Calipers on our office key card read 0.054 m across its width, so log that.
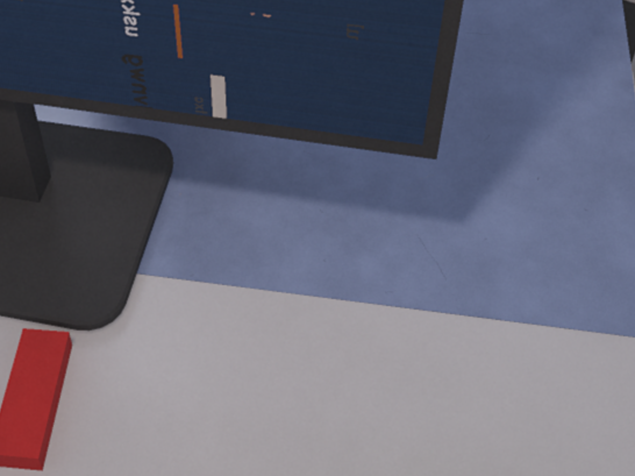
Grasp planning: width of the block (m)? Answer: 0.033 m
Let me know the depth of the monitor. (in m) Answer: 0.559 m
